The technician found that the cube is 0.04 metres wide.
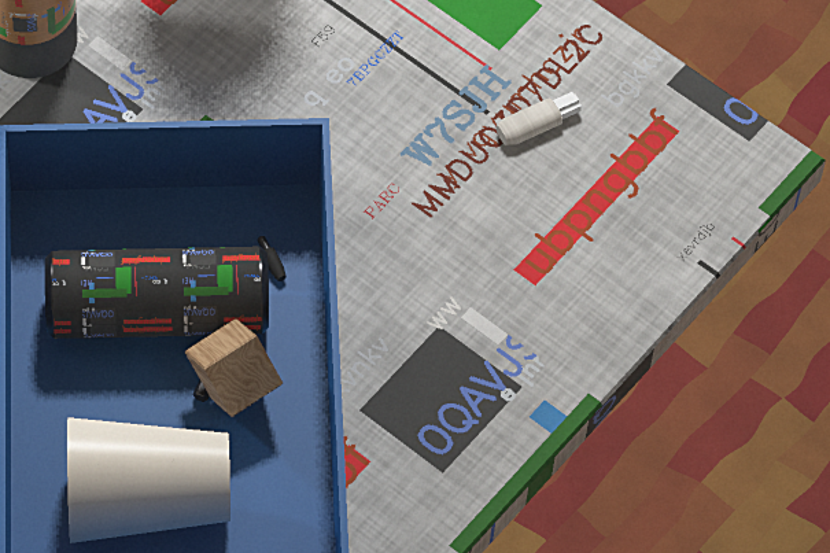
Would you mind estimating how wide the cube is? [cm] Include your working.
Real size = 4.0 cm (as stated)
Answer: 4.0 cm
